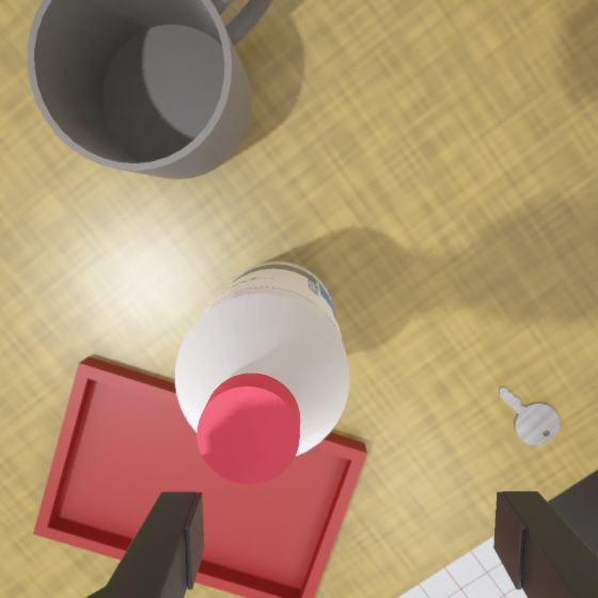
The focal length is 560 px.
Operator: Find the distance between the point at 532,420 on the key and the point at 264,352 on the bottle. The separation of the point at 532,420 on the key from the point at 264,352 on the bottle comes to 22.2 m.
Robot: Roughly 22.2 centimetres. The 22.2 m figure must have the wrong number or unit.
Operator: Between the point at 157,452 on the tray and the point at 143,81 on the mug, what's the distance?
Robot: approx. 21.7 centimetres
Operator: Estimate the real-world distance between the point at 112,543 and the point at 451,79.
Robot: approx. 33.9 centimetres
